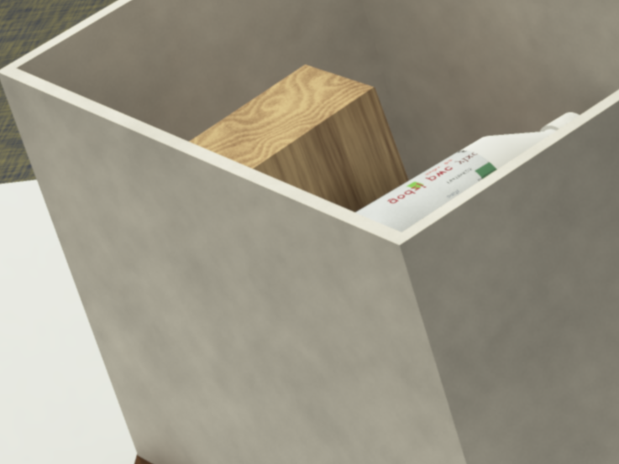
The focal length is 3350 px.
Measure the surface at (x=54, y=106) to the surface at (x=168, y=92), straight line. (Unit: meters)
0.1 m

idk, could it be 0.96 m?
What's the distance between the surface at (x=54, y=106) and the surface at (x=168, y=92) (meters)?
0.1 m

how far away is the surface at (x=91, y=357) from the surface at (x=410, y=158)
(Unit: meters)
0.2 m

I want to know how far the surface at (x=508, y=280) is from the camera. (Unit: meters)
1.34 m

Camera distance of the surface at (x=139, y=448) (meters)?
1.63 m

